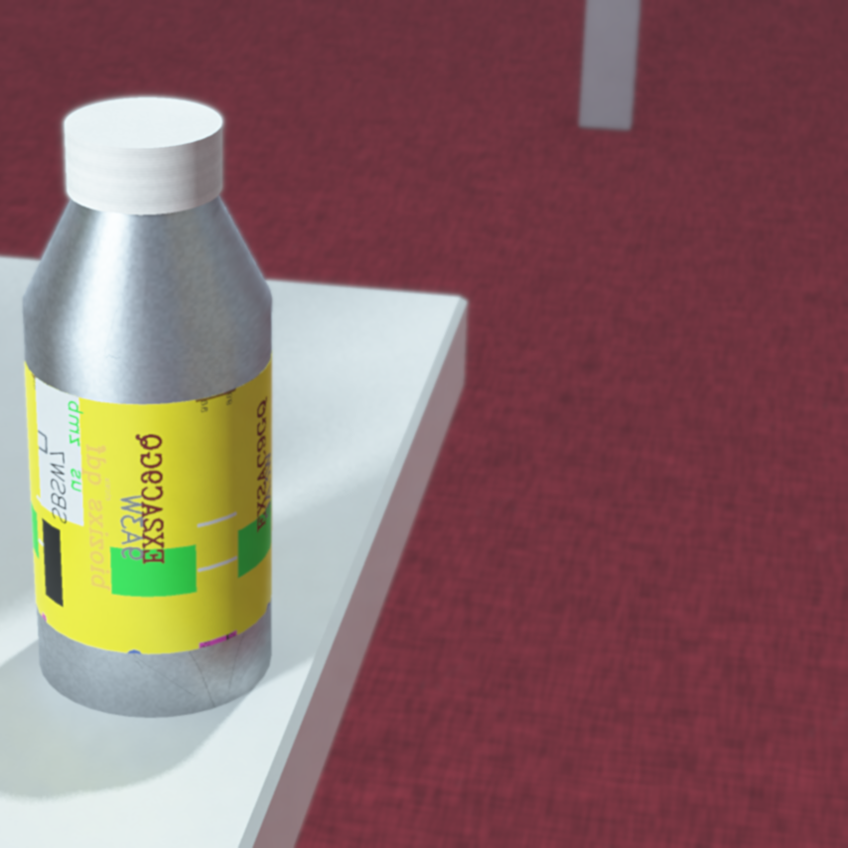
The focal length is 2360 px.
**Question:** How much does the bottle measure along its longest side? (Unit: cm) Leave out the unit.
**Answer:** 12.3

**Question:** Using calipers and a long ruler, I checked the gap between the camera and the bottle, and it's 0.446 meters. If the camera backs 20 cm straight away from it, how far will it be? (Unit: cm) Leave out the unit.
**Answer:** 64.6

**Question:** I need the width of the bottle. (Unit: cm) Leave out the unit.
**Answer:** 4.8

